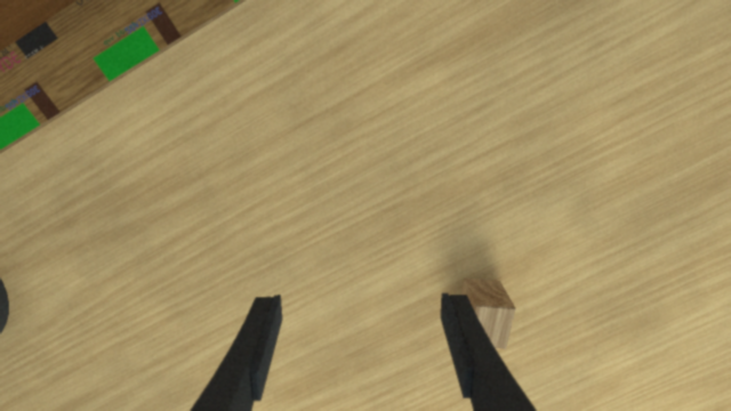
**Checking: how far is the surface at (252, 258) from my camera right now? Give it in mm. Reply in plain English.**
Somewhere near 306 millimeters.

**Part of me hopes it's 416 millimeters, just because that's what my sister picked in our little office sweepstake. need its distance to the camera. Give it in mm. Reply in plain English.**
306 millimeters or so.

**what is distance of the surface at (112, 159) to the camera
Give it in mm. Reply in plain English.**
Its depth is about 282 millimeters.

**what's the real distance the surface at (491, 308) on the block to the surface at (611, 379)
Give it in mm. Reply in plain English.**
Close to 131 millimeters.

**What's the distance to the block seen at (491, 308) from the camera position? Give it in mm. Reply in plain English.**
282 millimeters from the camera.

